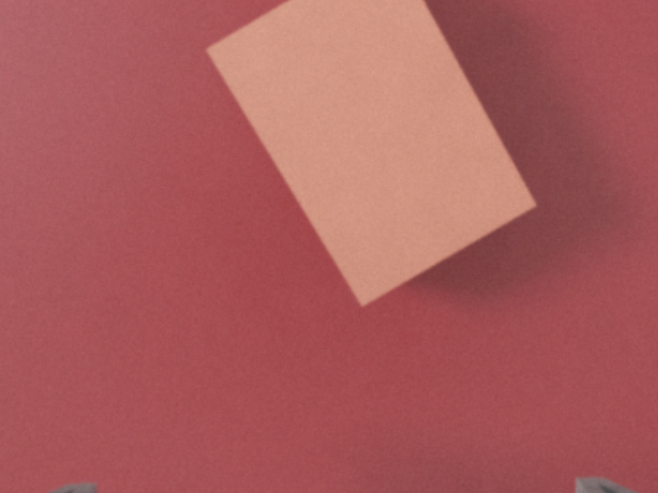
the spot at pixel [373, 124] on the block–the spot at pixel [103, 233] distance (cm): 6.3
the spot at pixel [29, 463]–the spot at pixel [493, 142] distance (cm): 11.7
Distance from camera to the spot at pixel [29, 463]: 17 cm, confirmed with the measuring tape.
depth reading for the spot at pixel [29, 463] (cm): 17
